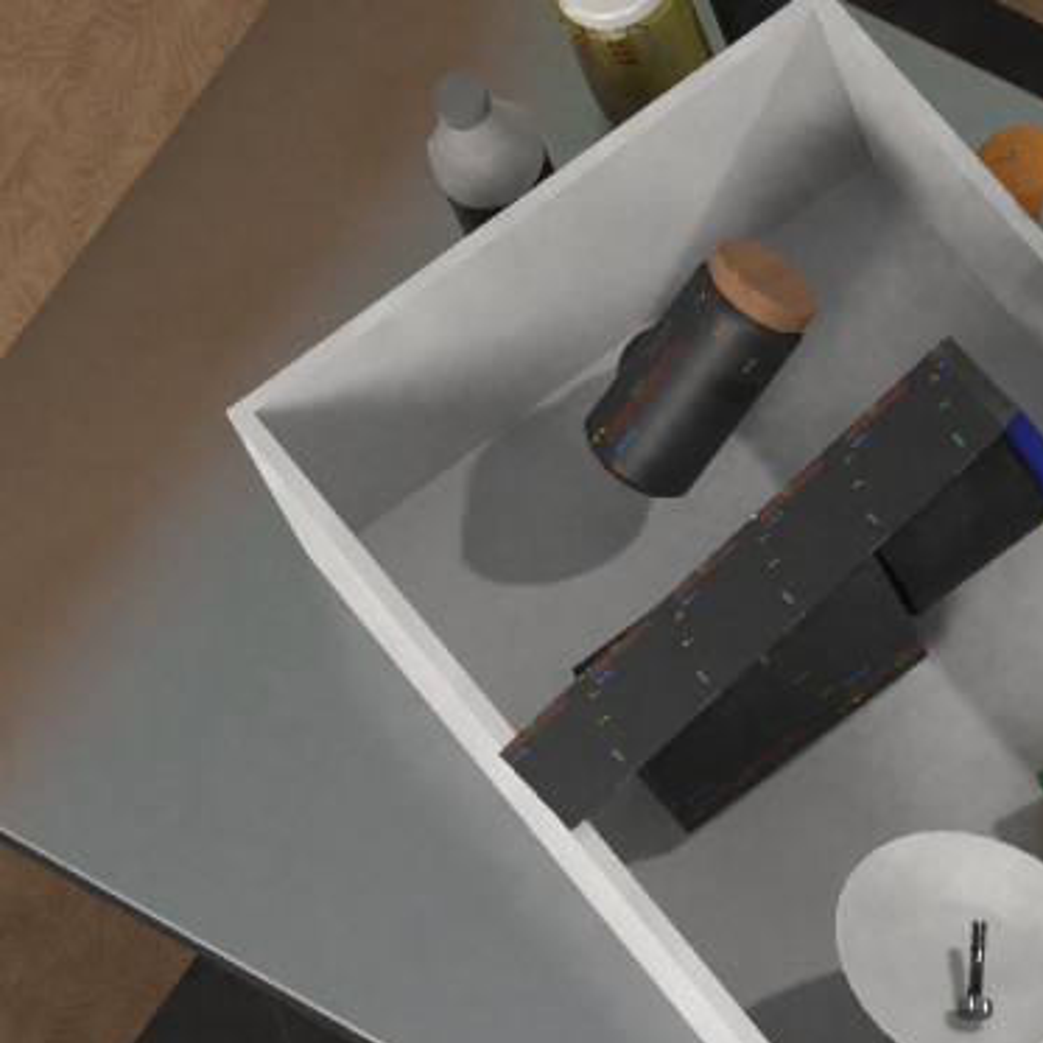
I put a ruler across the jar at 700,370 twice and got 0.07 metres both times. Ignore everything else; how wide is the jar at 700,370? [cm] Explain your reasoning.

Physical size = 7.0 cm (your figure)
There's nothing to calculate: the width is 7.0 cm.
